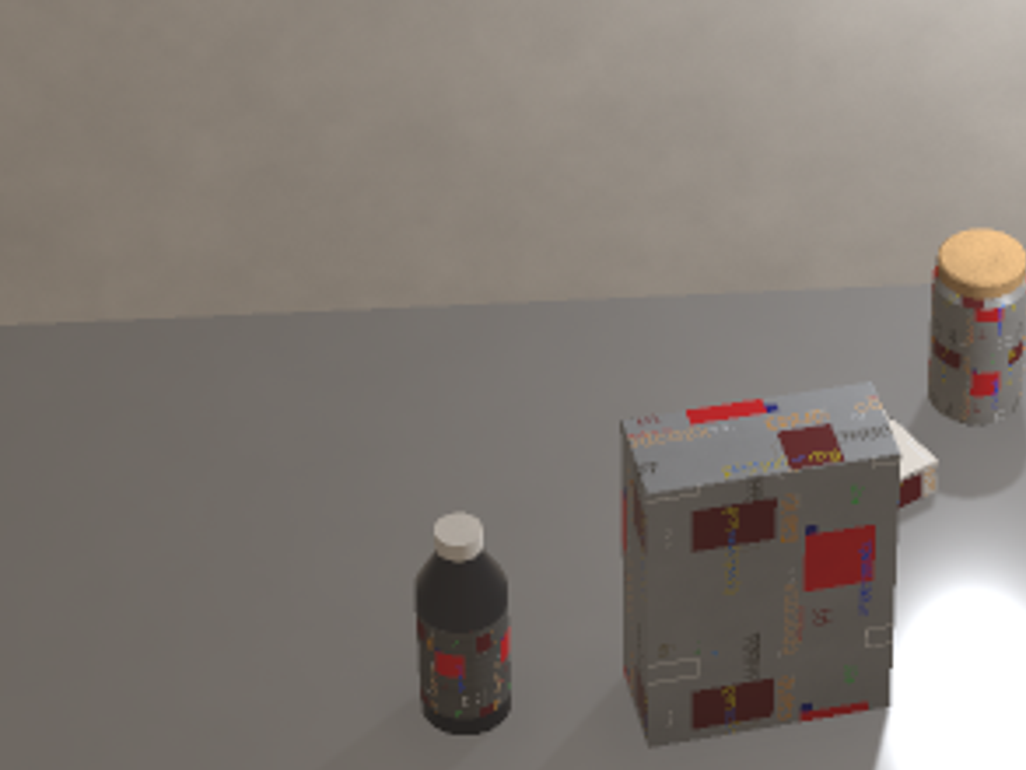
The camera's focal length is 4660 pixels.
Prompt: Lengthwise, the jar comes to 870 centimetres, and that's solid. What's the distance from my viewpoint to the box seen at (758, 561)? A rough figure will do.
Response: 288 centimetres

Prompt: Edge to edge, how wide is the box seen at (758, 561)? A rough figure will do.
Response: 17 centimetres

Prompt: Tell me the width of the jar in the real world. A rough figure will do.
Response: 6 centimetres

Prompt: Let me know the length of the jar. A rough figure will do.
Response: Roughly 13 centimetres. The 870 centimetres figure must have the wrong number or unit.

